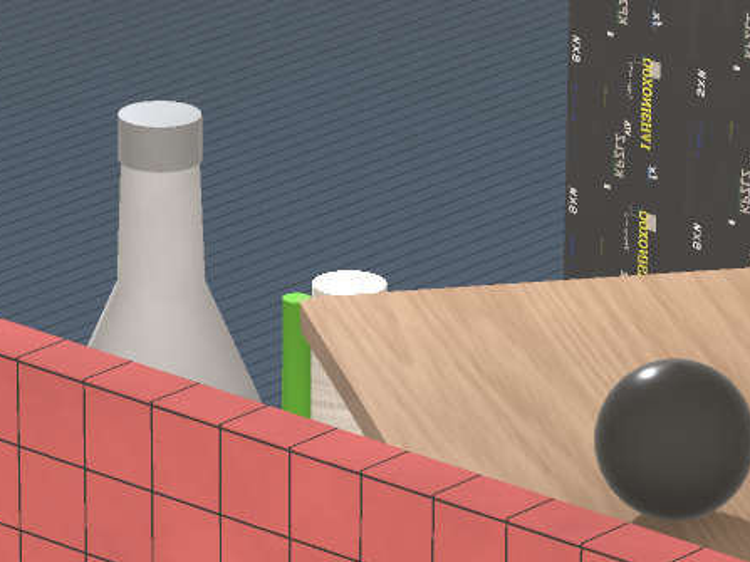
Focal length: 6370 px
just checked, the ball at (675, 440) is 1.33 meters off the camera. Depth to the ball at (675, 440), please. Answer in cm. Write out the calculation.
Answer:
Depth = 133.0 cm (your figure)
No estimate is needed, so the answer is 133.0 cm.
